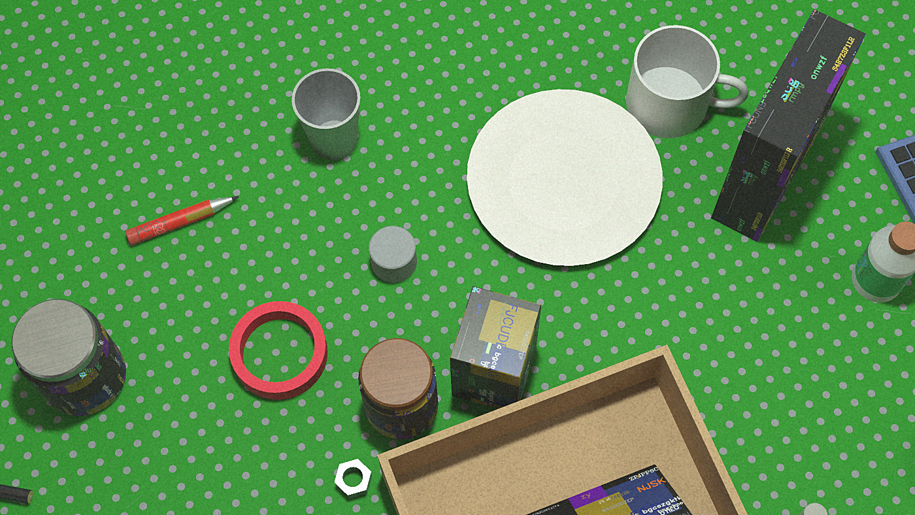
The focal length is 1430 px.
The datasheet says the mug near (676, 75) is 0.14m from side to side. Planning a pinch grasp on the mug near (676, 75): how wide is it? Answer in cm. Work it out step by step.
True size = 14.0 cm (from the question)
No estimate is needed, so the answer is 14.0 cm.
